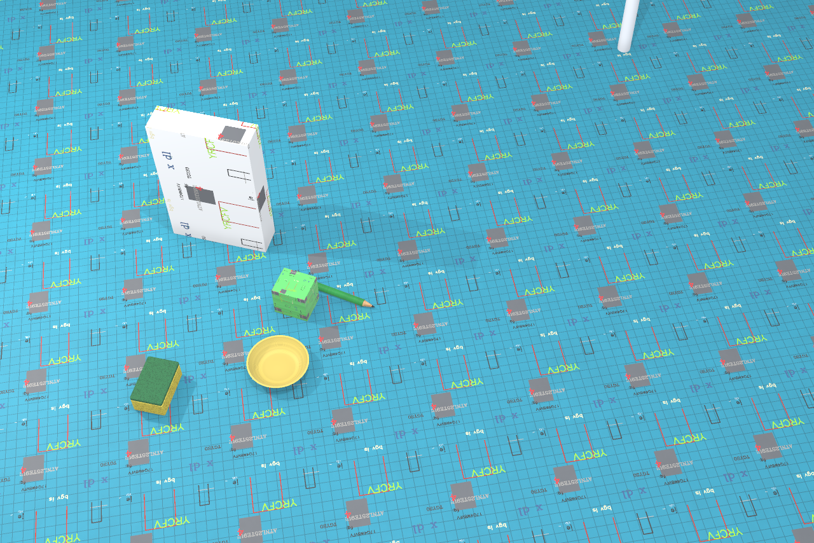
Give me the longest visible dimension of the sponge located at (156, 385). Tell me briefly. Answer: Estimated 0.1 m.
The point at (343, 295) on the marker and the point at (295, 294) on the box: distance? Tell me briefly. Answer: Around 0.1 m, point to point.
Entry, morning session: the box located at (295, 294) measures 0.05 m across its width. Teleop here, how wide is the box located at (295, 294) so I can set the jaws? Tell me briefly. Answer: 0.05 m, going by the figure you gave.
